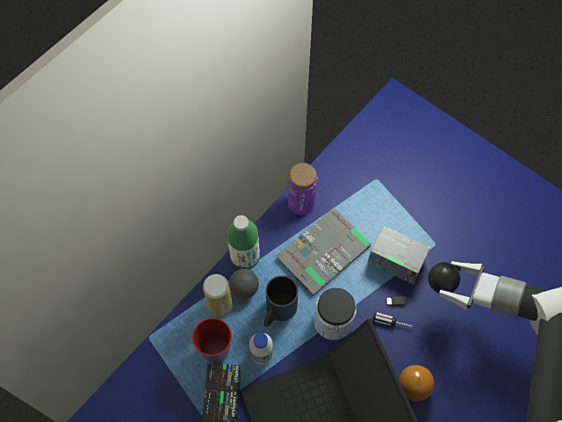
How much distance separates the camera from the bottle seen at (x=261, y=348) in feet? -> About 5.1 feet.
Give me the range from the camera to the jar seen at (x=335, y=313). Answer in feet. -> About 5.1 feet.
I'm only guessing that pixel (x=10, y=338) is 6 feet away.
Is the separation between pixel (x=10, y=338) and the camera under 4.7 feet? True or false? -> False.
